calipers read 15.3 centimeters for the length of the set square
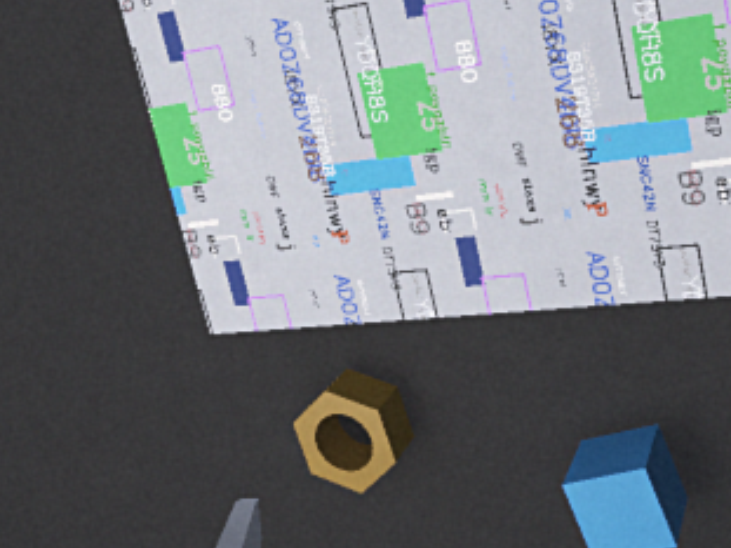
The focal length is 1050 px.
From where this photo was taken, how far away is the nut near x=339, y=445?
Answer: 36.5 centimeters
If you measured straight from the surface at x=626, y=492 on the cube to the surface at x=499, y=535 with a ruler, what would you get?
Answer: 6.7 centimeters
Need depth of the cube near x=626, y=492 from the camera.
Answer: 30.5 centimeters
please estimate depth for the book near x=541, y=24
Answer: 28 centimeters
